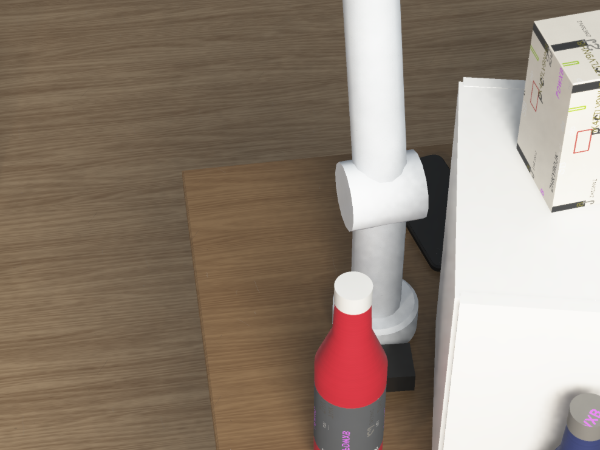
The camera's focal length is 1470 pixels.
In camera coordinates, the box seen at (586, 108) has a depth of 1025 mm.
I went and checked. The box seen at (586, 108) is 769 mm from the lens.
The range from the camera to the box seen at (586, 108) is 769 mm.
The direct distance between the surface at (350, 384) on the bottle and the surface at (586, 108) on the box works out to 229 mm.
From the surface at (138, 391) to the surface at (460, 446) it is 831 mm.
